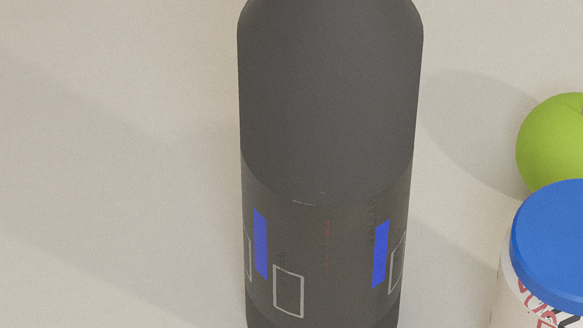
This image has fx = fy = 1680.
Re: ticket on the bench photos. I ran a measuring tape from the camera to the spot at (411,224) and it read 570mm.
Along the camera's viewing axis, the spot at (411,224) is 570mm out.
